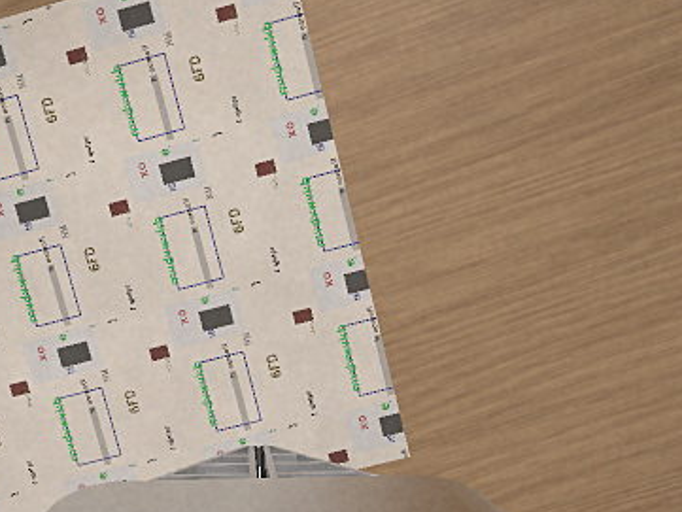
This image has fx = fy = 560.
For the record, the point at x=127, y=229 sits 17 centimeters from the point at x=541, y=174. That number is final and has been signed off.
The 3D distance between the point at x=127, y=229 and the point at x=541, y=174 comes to 17 centimeters.
